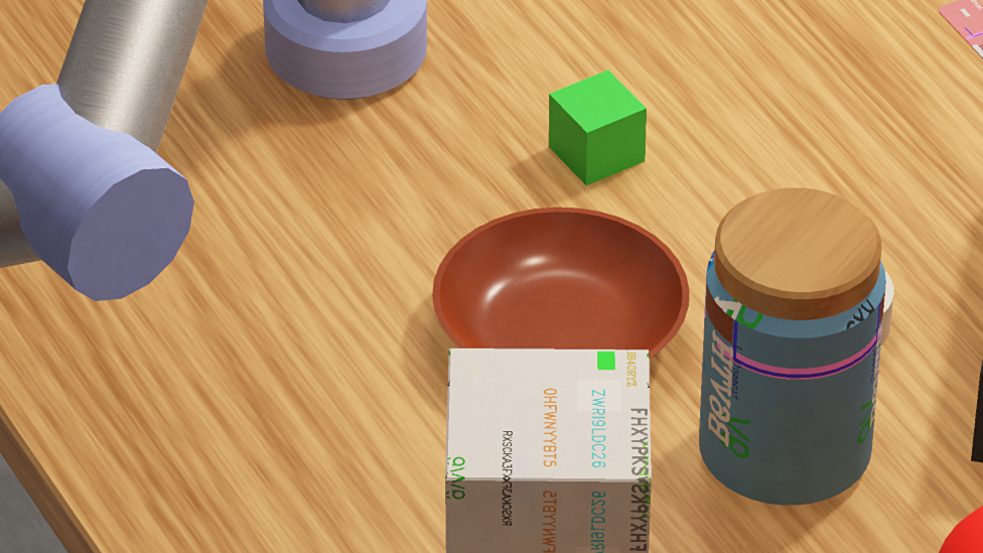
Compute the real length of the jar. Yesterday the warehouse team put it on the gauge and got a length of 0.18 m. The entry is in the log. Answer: 0.18 m
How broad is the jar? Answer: about 0.1 m
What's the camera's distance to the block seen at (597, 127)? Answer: about 2.62 m
